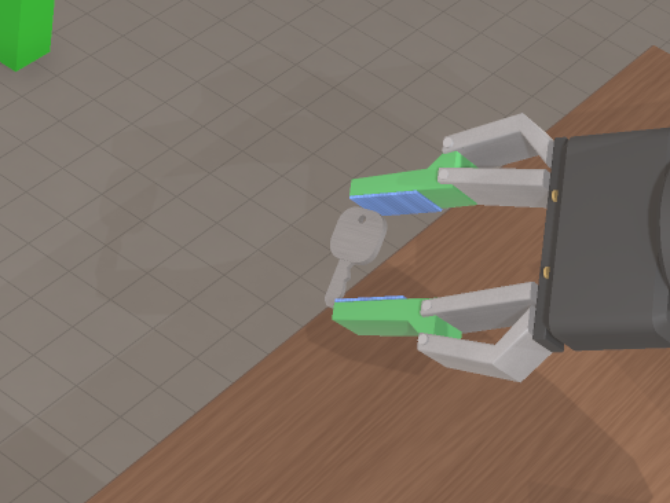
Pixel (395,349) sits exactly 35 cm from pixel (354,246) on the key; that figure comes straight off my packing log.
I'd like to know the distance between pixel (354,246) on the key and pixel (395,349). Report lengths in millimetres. I'll go with the given 350 millimeters.
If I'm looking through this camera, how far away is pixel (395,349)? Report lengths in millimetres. It's 1514 millimeters away.
